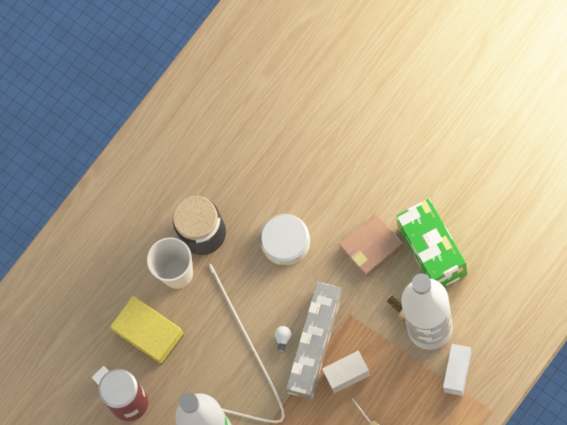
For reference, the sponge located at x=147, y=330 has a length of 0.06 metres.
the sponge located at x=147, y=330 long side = 0.06 metres.
